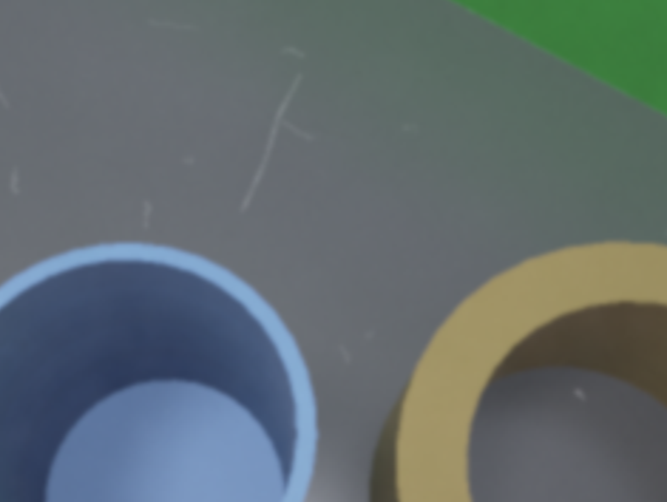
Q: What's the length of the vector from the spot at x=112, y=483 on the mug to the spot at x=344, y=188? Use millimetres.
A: 107
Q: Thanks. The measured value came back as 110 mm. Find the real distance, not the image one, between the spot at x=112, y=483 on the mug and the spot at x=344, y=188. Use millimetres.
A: 110
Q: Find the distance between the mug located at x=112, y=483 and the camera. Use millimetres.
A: 210
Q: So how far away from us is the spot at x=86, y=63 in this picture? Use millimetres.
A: 270
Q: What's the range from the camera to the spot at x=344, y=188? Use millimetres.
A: 258
